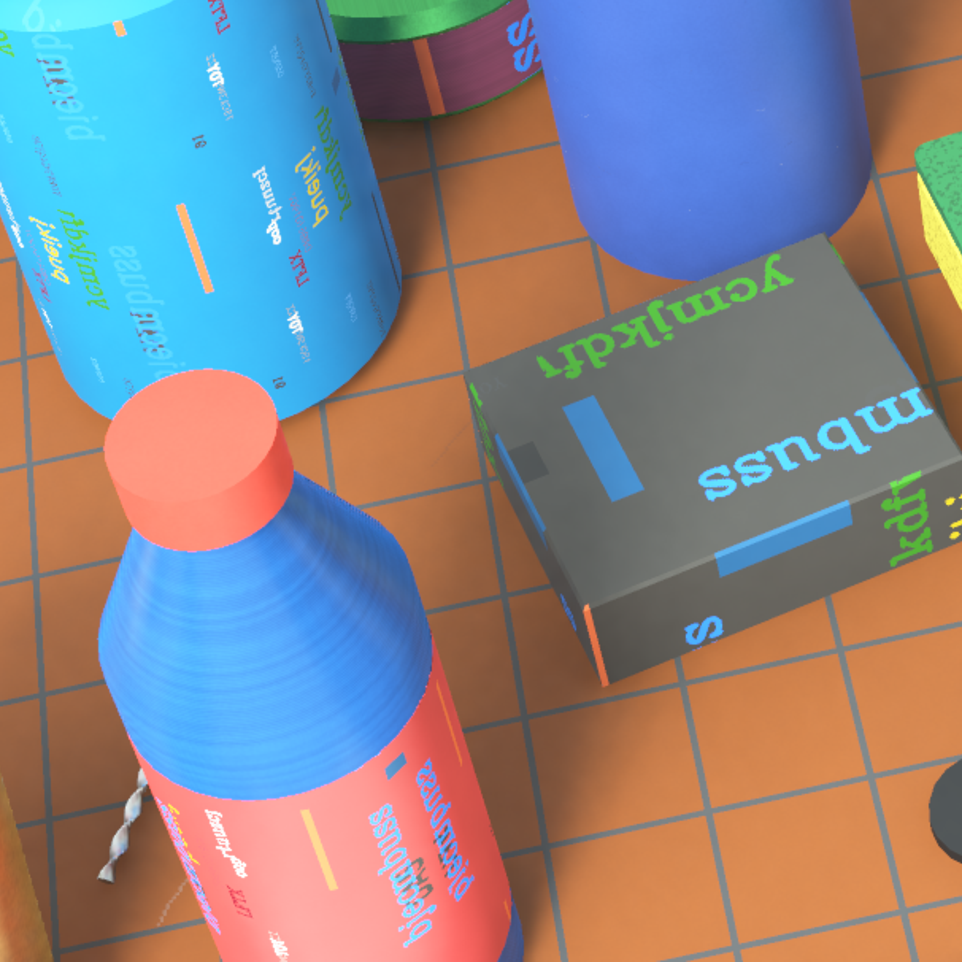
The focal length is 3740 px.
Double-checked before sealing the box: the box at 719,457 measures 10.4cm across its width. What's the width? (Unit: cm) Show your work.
Actual size = 10.4 cm (given)
No estimate is needed, so the answer is 10.4 cm.
